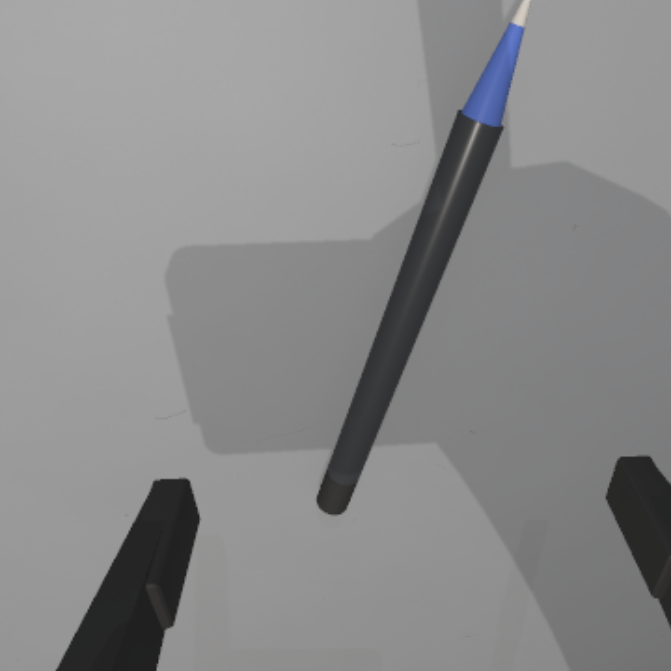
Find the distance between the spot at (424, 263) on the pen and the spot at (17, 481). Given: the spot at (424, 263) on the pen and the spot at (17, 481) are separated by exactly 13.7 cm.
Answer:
I get 13.7 cm.
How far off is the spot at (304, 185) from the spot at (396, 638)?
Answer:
Straight line: 19 cm.
